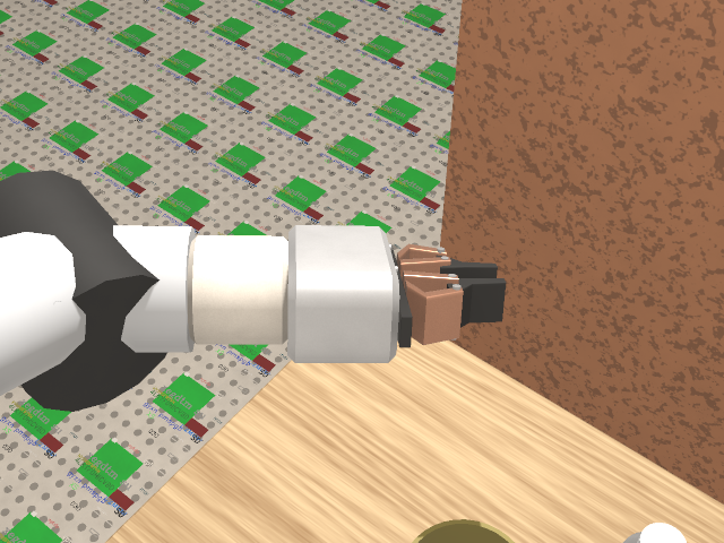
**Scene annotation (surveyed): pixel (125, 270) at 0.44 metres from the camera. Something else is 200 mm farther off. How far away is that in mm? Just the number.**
640

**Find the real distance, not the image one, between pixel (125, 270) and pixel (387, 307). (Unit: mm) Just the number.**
122

